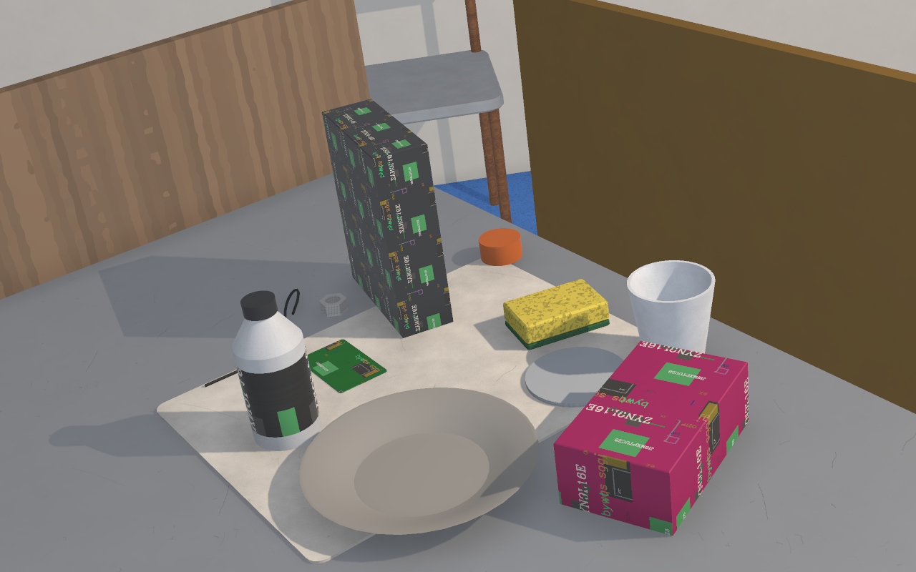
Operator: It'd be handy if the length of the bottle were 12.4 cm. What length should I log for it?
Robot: 14.6 cm.
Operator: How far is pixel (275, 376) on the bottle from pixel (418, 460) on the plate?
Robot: 14.3 cm.
